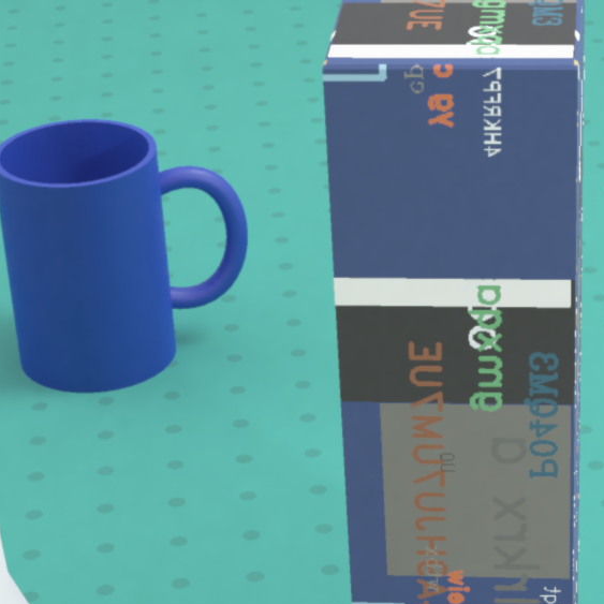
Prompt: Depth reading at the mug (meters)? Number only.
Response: 0.948

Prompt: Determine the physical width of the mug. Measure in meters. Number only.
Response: 0.106

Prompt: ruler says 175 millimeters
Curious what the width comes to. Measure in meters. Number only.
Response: 0.175

